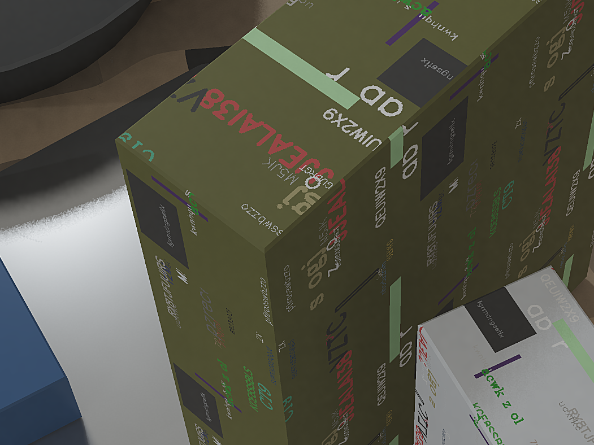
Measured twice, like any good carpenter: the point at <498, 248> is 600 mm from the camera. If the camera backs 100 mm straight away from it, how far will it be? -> 700 mm
